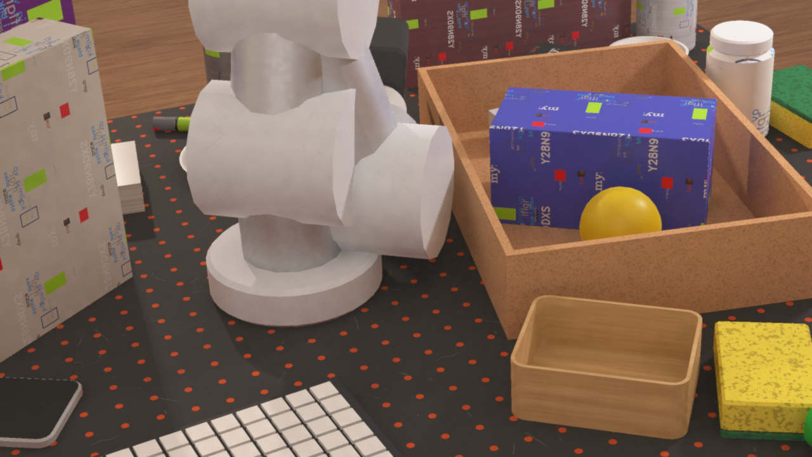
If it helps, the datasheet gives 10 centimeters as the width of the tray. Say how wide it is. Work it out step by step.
True size = 10.0 cm (as stated)
So the width is 10.0 cm.
